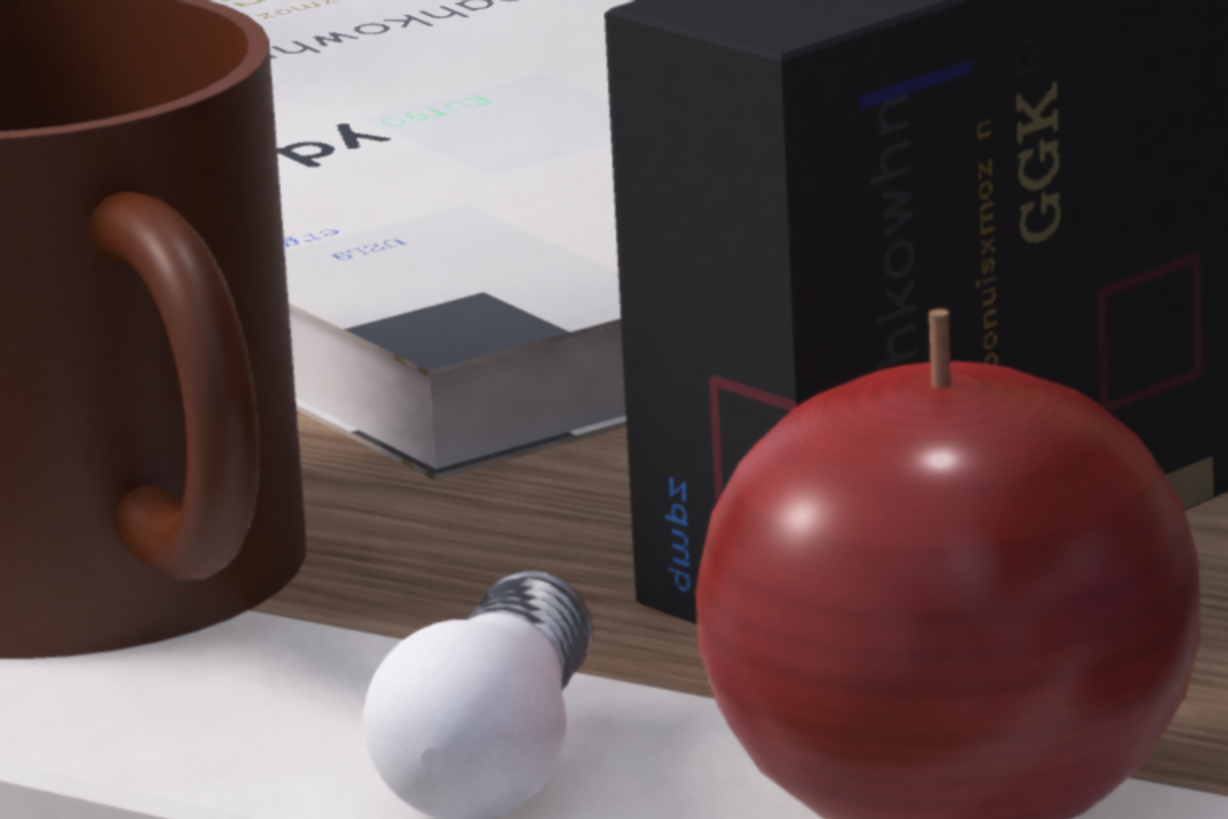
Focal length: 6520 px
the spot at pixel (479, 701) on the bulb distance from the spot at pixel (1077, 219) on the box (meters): 0.132
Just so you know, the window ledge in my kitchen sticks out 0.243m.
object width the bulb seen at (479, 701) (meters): 0.026
